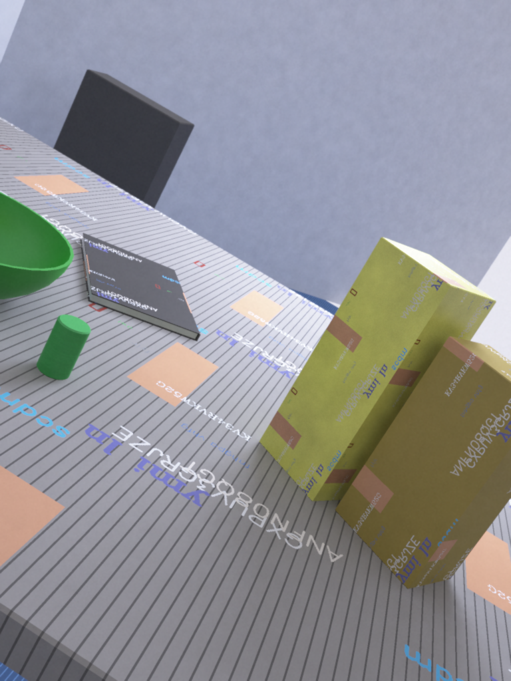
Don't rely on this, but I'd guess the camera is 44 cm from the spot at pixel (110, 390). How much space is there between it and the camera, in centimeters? Approximately 60.8 cm
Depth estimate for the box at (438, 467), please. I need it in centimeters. Approximately 56 cm
